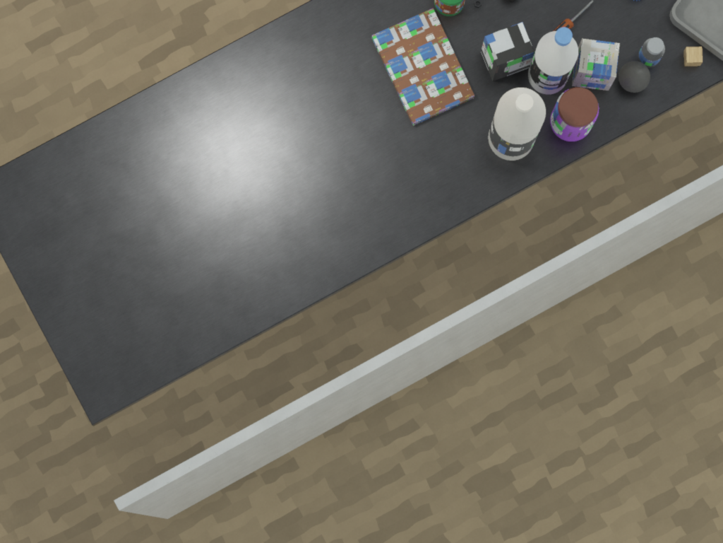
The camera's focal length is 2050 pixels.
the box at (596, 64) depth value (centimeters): 379
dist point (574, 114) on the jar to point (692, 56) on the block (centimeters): 29
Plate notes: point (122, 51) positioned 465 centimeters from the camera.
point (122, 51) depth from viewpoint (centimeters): 465
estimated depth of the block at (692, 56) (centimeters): 388
